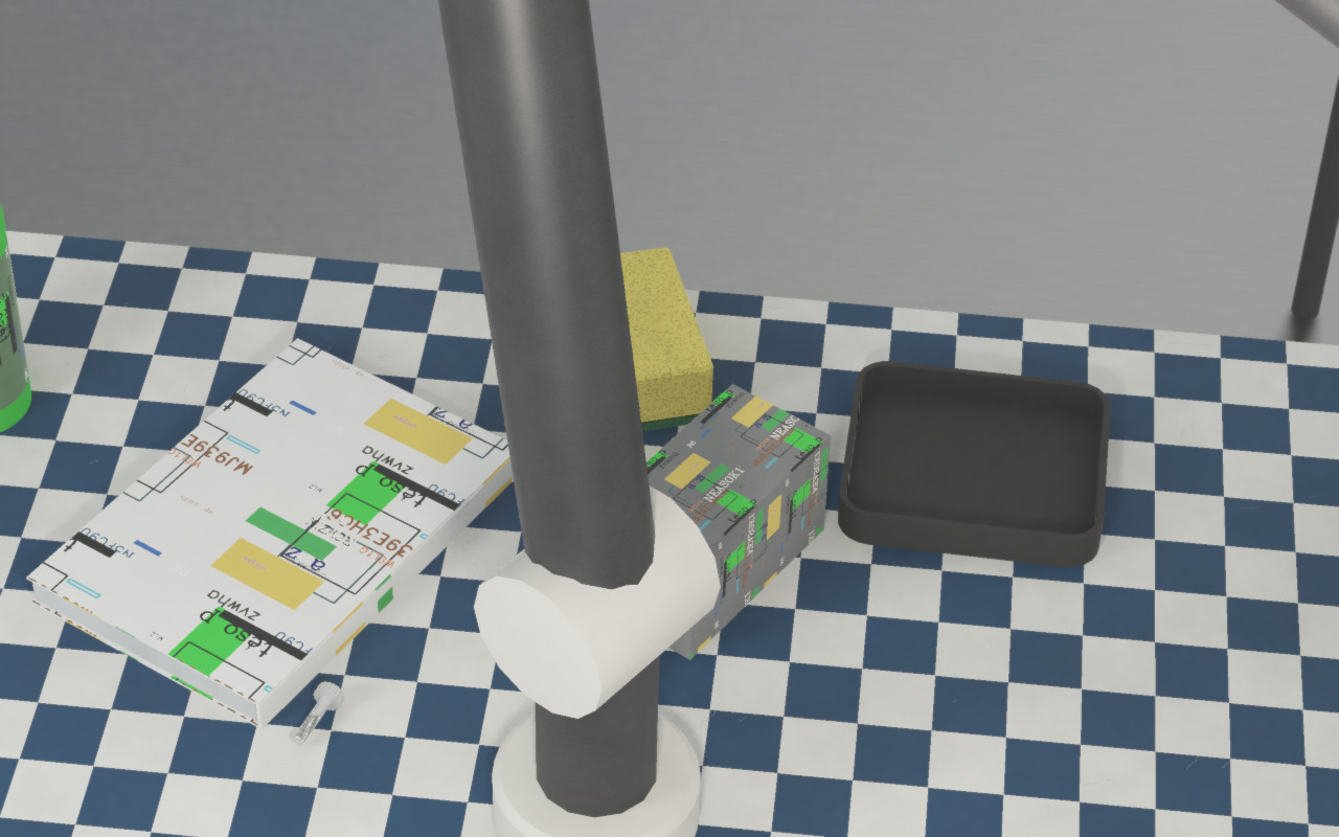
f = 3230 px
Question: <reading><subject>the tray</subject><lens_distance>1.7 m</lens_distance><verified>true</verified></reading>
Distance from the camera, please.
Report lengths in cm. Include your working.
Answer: Depth ≈ 170.0 cm, as given
Answer: 170.0 cm
